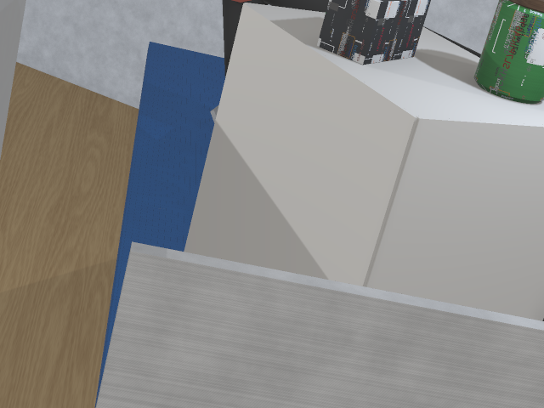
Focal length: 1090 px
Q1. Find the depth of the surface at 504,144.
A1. roughly 119.6 centimeters

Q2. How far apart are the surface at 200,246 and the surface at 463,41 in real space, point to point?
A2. roughly 330.6 centimeters

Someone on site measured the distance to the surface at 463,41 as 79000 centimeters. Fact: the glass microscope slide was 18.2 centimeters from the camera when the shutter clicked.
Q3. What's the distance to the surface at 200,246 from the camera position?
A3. roughly 151.6 centimeters

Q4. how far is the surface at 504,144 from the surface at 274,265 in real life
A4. roughly 32.7 centimeters

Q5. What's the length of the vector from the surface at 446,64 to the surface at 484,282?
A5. roughly 29.1 centimeters

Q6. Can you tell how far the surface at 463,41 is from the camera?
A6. 79000 centimeters can't be right. It looks like about 460.5 centimeters.

